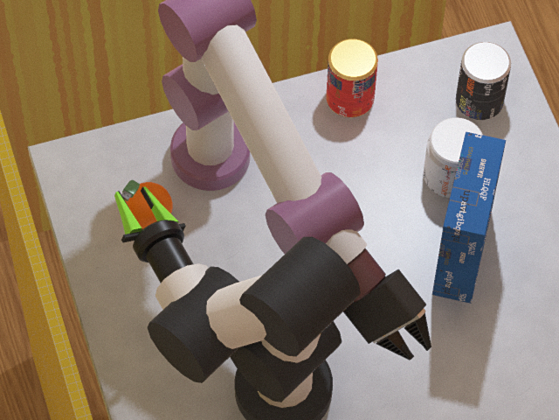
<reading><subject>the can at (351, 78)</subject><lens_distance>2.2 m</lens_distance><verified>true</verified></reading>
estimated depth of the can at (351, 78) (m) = 2.2
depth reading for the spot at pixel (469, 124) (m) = 2.2
